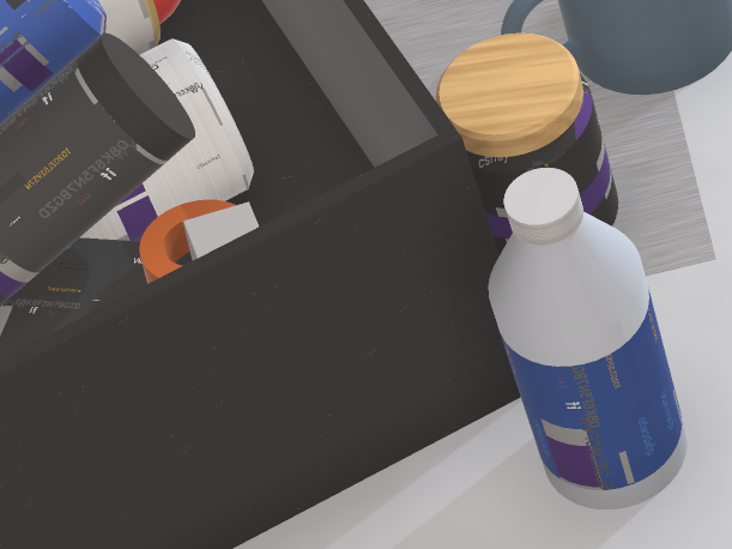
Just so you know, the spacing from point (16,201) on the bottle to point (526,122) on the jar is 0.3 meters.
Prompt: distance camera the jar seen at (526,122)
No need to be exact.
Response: The depth is 1.7 meters.

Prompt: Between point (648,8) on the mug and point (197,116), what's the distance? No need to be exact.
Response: I get 0.3 meters.

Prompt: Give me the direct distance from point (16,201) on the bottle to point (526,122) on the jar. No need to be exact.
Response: 0.3 meters, as you mentioned.

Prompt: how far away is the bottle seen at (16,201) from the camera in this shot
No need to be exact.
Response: It's 1.7 meters away.

